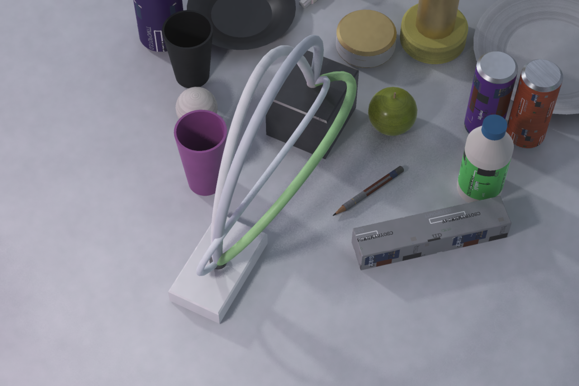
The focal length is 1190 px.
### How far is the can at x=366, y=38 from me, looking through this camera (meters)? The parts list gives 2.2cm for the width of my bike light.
The can at x=366, y=38 sits 1.67 meters from the camera.

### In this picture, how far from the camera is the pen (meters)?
The distance between the lens and the pen is 1.57 meters.

